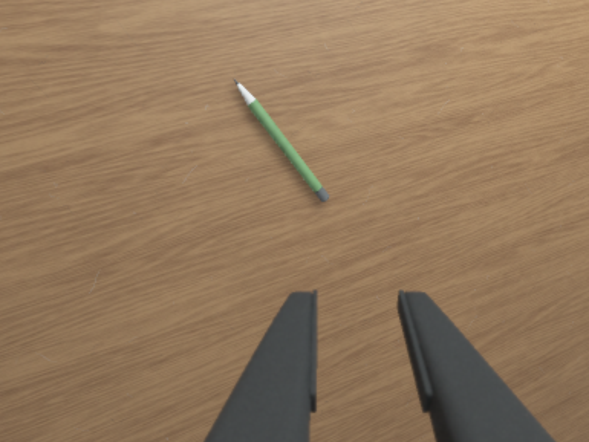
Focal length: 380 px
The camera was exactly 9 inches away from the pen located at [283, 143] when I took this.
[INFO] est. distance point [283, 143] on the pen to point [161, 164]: 3 inches
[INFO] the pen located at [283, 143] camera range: 9 inches
